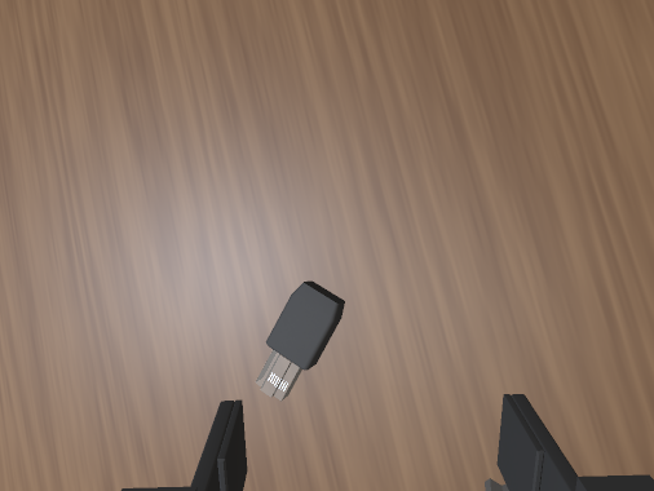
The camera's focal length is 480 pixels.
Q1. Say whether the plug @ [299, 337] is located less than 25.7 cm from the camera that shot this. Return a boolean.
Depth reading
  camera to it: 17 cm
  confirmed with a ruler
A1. True

